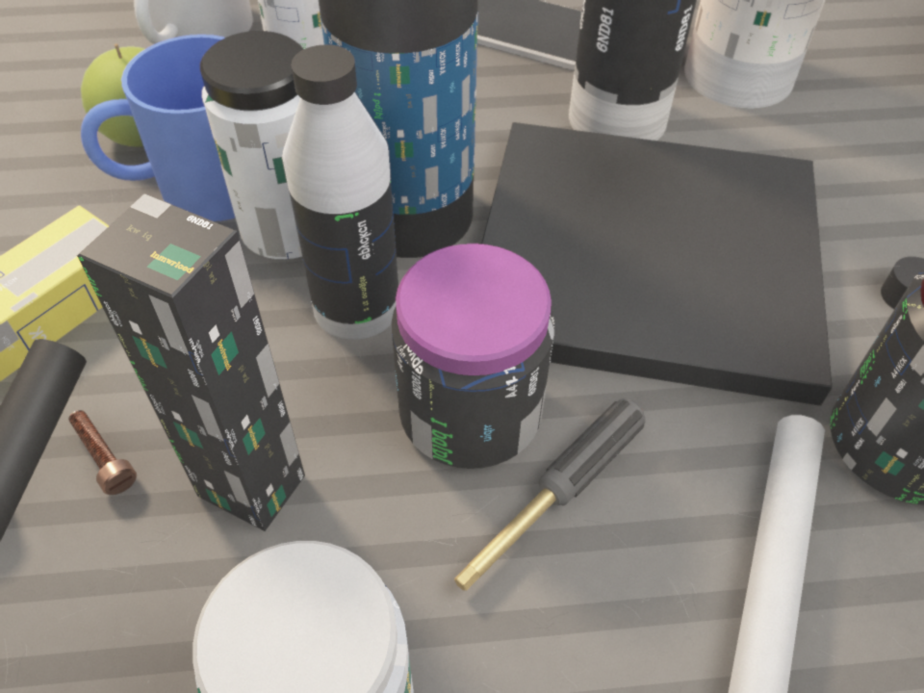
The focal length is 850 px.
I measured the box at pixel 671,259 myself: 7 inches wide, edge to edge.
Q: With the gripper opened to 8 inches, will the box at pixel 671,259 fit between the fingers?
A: Yes
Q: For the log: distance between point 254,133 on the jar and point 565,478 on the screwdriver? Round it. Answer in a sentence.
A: It comes to 8 inches.
